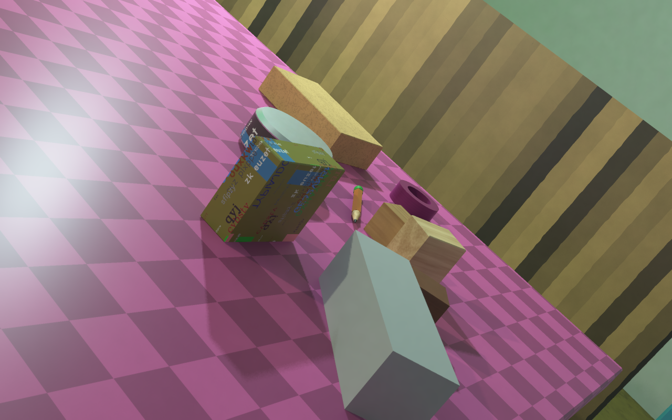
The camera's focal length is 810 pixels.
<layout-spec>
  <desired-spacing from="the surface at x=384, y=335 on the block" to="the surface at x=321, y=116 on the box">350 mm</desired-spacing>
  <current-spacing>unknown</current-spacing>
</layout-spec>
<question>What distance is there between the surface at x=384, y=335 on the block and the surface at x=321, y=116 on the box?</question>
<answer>About 435 mm.</answer>
